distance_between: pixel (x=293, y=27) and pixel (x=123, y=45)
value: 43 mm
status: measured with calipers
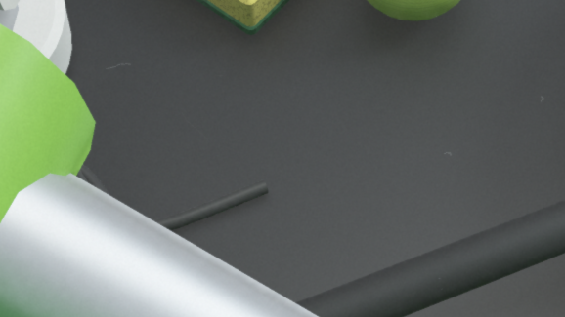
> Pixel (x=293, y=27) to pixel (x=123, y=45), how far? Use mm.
43
